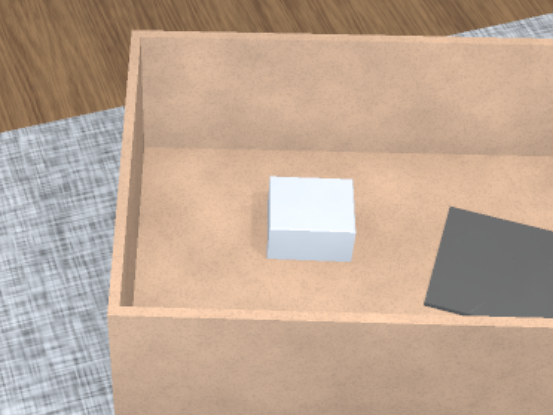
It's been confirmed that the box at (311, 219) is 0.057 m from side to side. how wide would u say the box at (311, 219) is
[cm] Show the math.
Actual size = 5.7 cm (your figure)
There's nothing to calculate: the width is 5.7 cm.
